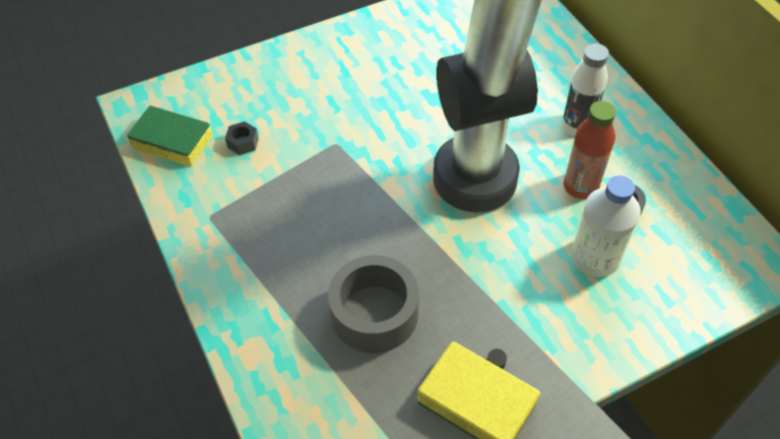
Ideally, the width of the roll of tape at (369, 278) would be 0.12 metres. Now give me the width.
0.098 metres

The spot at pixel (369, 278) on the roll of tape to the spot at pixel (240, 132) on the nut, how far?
0.301 metres

